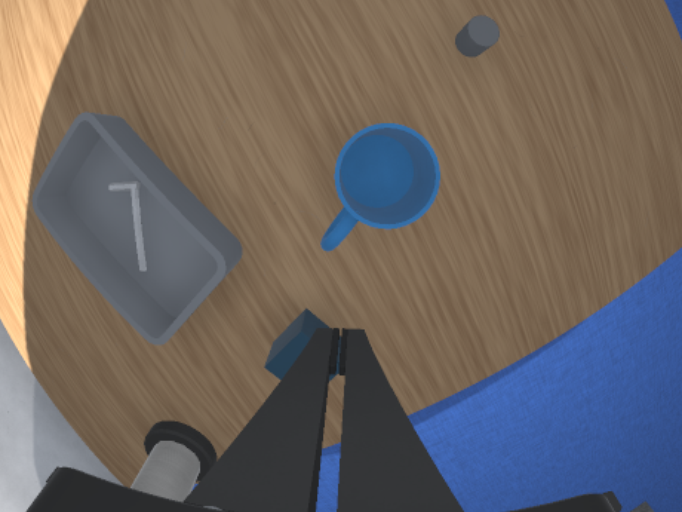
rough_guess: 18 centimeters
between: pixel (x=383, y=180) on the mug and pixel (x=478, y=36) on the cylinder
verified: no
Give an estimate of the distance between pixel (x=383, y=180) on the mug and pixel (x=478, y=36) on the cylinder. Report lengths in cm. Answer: I get 14.2 centimeters.
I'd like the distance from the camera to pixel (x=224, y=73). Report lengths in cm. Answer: Around 28.7 centimeters.
